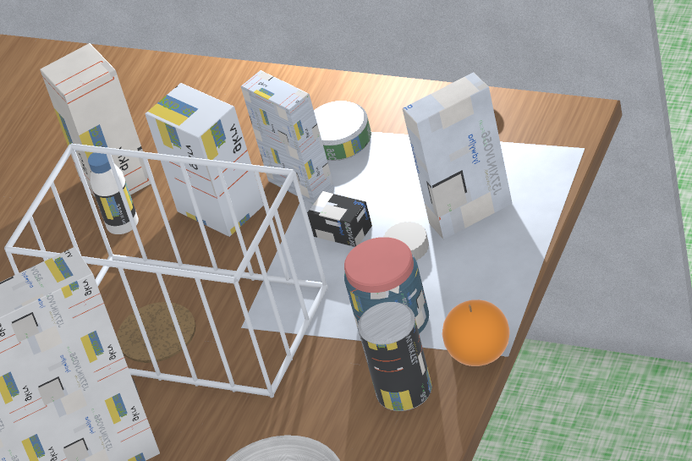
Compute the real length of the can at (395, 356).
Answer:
Roughly 13 cm at its longest.
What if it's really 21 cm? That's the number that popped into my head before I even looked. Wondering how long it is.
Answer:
13 cm.
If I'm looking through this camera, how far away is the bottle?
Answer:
Roughly 312 cm.
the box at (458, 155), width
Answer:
It's about 11 cm across.
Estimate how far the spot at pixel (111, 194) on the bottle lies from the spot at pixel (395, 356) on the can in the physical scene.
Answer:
~52 cm
